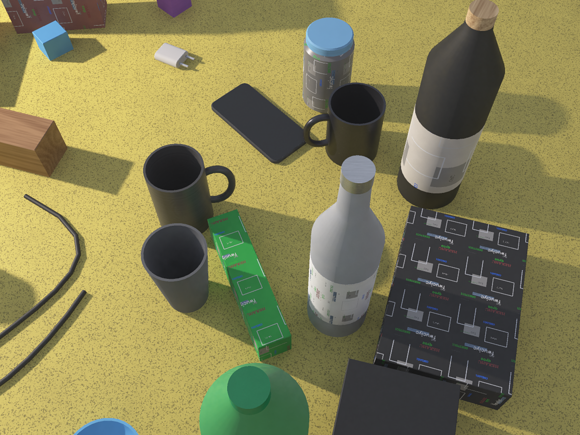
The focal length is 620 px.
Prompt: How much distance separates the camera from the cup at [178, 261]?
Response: 30.9in

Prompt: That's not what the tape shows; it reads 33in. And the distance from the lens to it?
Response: 33in

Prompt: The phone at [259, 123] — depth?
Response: 39.9in

